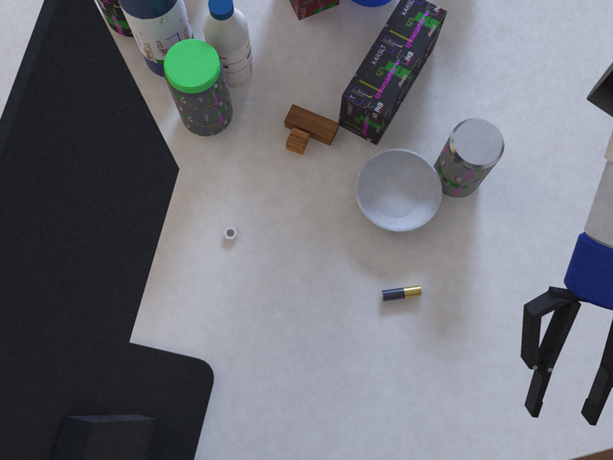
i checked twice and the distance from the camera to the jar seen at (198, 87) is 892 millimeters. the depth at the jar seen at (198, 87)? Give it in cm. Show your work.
Distance = 89.2 cm (your figure)
There's nothing to calculate: the depth is 89.2 cm.
